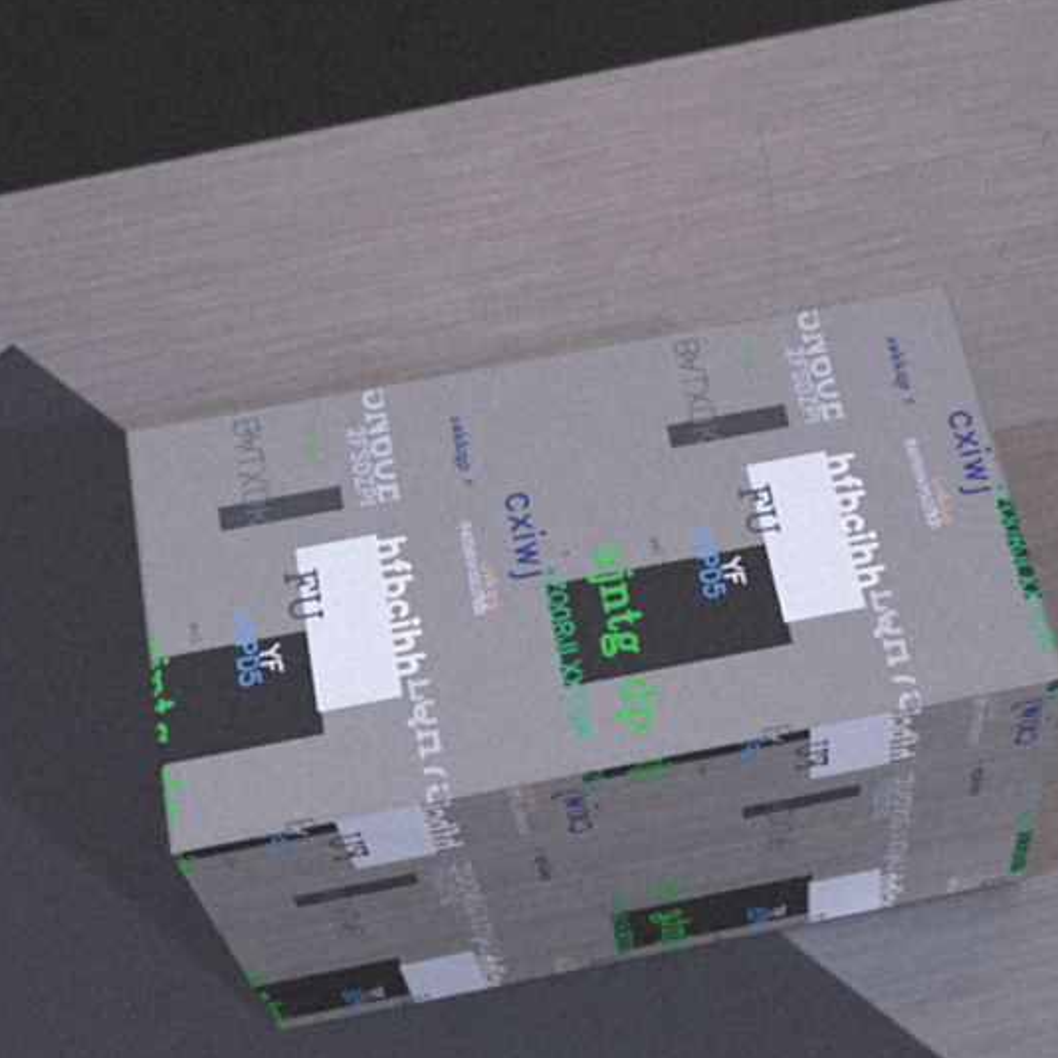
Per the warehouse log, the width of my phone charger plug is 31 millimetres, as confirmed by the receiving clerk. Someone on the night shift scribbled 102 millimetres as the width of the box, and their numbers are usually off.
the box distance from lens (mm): 324
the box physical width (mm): 123
